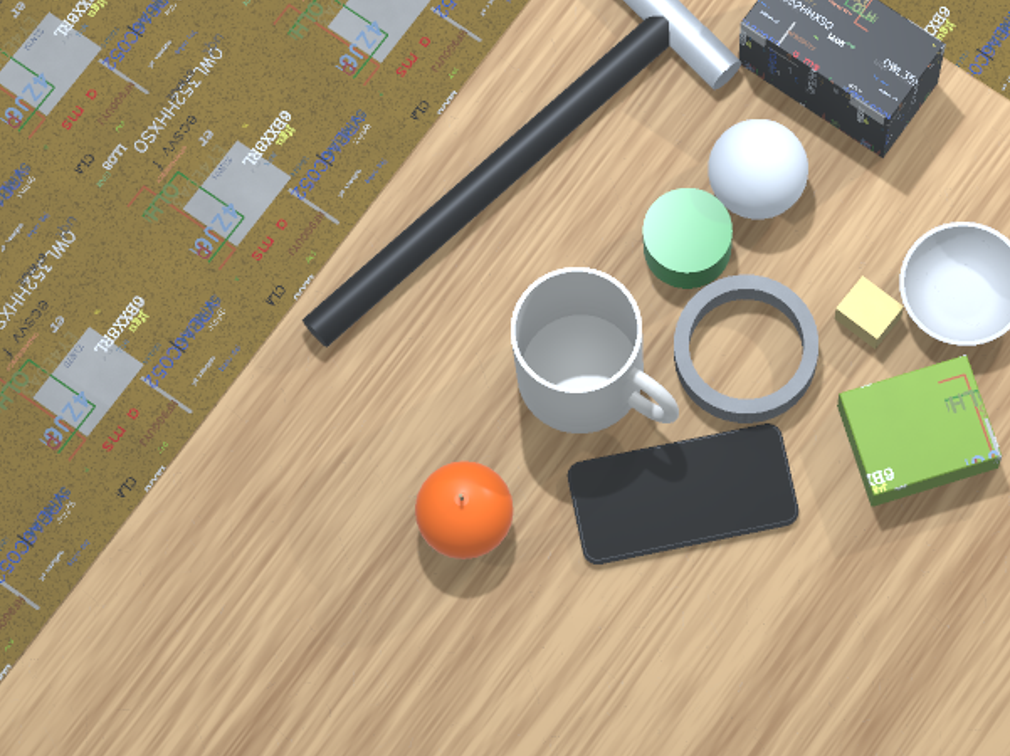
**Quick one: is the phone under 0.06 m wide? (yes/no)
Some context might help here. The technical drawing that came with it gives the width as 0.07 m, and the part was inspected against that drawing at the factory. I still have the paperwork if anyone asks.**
no

